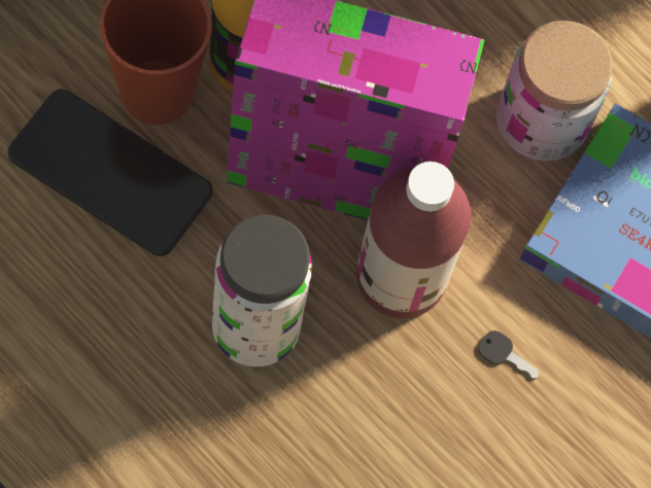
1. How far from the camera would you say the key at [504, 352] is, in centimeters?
143 cm
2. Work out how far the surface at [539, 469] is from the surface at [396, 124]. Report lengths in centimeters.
28 cm
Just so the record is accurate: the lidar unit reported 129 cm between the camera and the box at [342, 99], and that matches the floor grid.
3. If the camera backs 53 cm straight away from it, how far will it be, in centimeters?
182 cm
